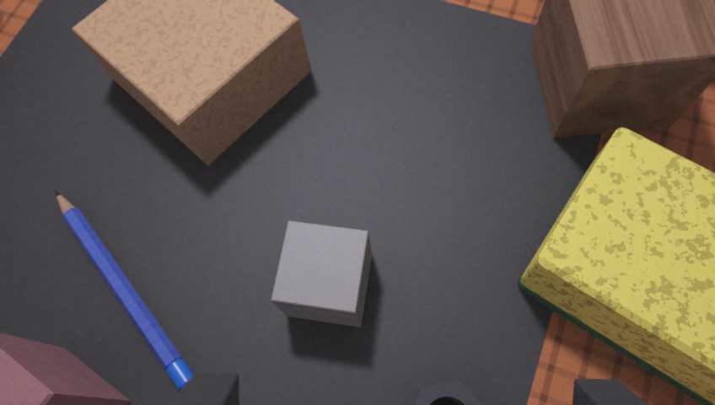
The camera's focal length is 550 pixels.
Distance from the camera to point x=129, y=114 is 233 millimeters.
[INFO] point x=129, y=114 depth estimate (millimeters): 233
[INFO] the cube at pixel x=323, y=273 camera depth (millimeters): 173
